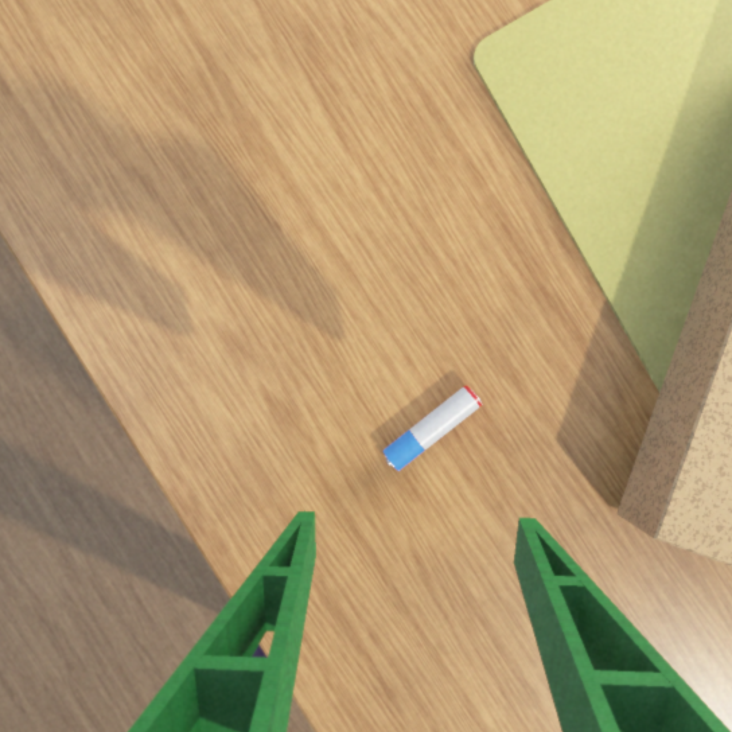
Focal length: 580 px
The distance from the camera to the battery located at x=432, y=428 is 23.2 centimetres.
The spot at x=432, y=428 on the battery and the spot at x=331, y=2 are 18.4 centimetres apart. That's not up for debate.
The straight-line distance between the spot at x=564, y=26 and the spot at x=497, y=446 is 17.6 centimetres.
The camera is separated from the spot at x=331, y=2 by 24.3 centimetres.
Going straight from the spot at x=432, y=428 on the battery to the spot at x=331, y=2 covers 18.4 centimetres.
